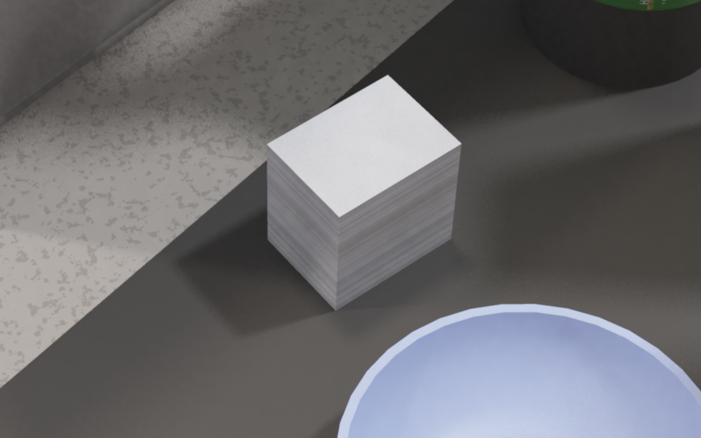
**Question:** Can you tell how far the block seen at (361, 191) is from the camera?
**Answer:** Roughly 62.5 centimeters.

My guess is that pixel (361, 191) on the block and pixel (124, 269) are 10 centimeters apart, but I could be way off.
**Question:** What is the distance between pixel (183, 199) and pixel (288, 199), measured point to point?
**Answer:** Roughly 5.5 centimeters.

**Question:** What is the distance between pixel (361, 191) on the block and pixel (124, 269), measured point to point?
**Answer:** Roughly 9.2 centimeters.

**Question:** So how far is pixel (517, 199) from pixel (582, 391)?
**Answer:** Roughly 8.9 centimeters.

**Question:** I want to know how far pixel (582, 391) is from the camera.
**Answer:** Roughly 62.5 centimeters.

